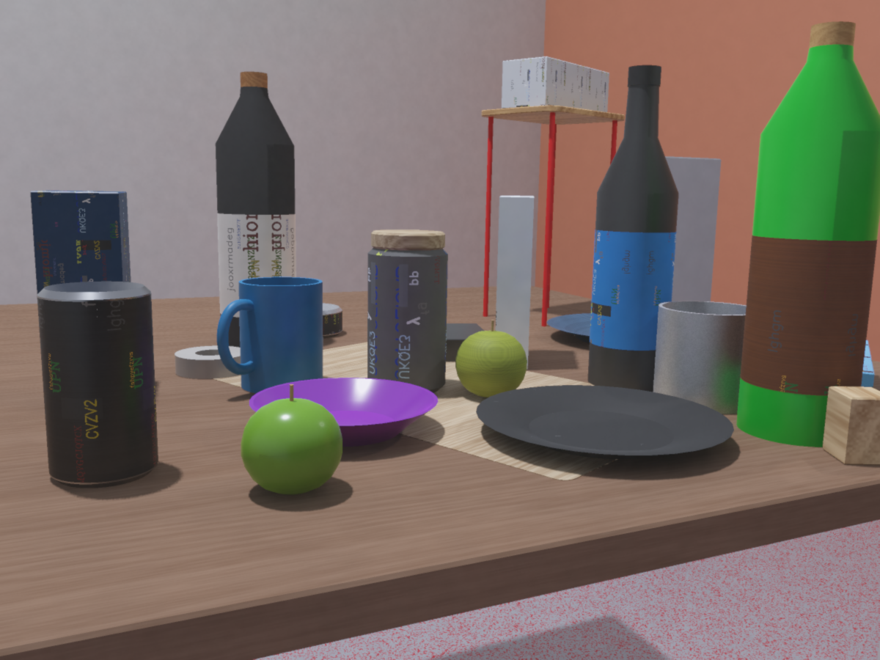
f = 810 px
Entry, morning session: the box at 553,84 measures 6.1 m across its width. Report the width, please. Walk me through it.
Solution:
6.1 m can't be right, so I'll go by the picture.
Depth ≈ 109.5 cm
Edge pixels: (554, 104), (556, 58)
Span in pixels = √((556 - 554)² + (104 - 58)²) = 46 px
Real span = depth · span in pixels / focal length = 109.5 · 46 / 810 = 6.2 cm
